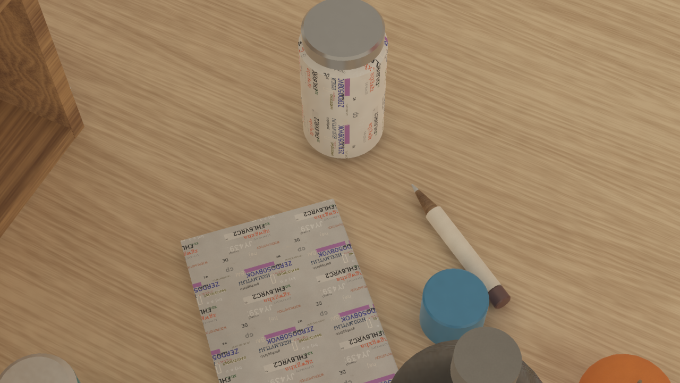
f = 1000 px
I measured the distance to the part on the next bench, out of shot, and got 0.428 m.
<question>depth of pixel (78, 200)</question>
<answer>0.852 m.</answer>
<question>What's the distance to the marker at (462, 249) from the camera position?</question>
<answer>0.808 m.</answer>
